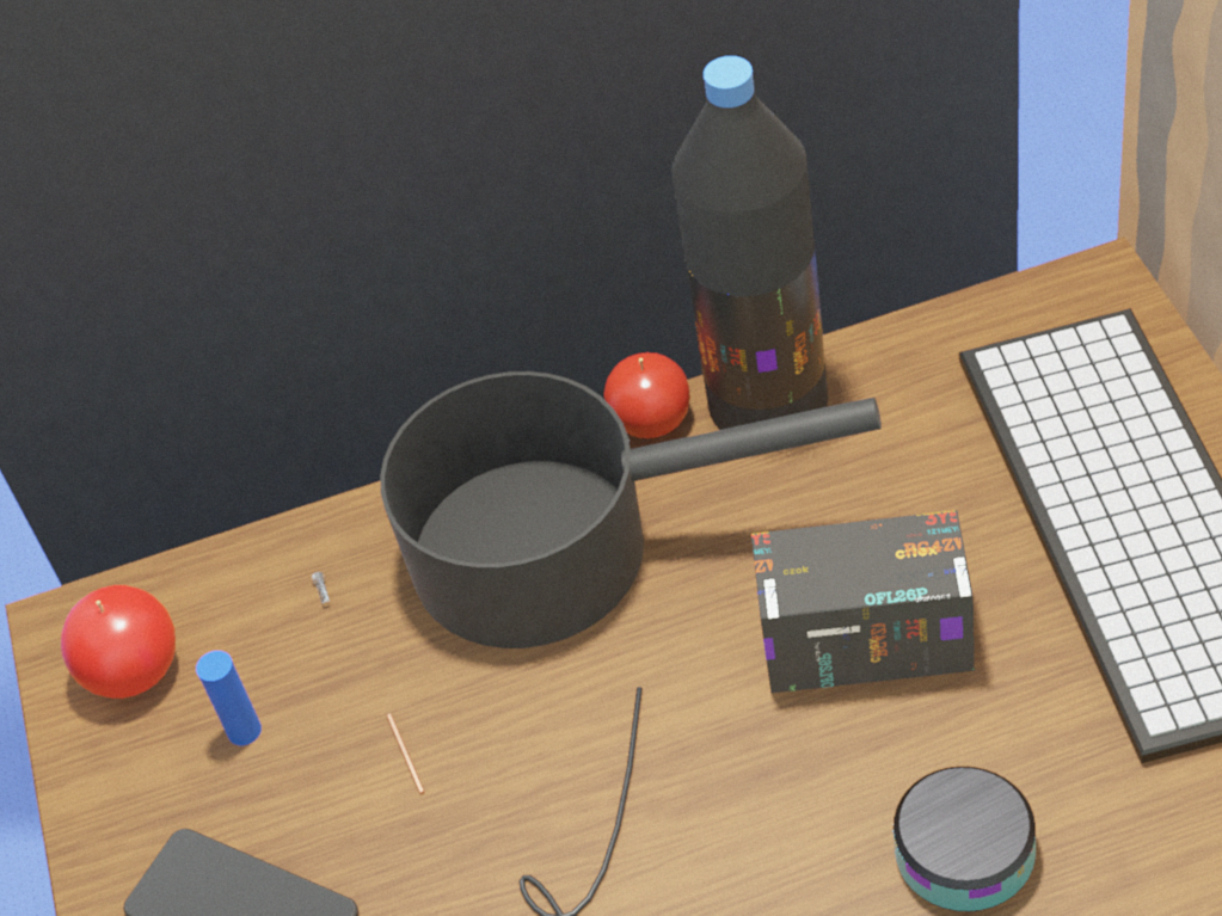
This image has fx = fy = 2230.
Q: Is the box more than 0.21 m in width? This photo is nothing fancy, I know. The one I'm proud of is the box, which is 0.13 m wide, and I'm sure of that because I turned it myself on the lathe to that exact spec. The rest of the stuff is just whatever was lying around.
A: No.
